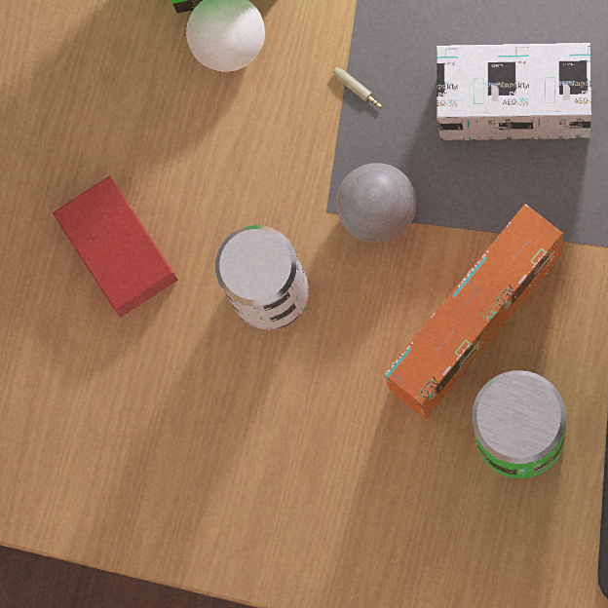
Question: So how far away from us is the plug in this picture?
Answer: Somewhere near 2.3 m.

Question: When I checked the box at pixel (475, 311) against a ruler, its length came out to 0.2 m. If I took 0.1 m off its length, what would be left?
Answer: Going by the figure you gave, it's 0.1 m.

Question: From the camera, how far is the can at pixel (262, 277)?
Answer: 2.3 m.

